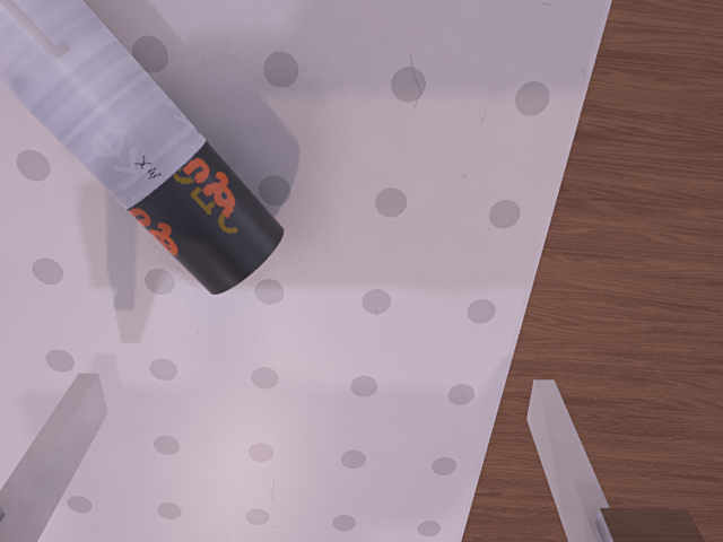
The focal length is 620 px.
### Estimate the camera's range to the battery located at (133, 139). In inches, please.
4.4

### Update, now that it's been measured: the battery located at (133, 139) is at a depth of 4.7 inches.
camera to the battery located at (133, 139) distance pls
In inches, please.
4.7

